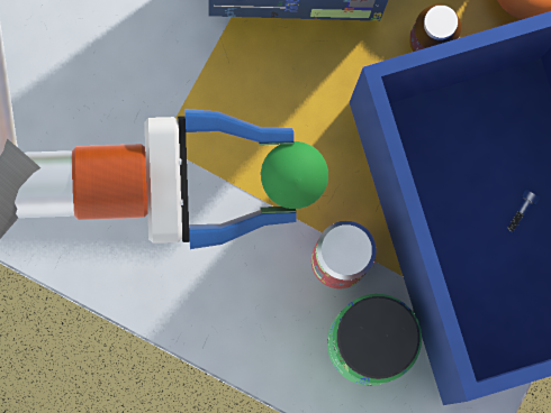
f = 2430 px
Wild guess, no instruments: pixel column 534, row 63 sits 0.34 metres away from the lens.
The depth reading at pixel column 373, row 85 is 2.1 metres.
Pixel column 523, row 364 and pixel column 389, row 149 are 0.31 metres apart.
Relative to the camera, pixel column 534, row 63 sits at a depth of 2.32 metres.
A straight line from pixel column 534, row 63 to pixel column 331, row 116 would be 0.2 metres long.
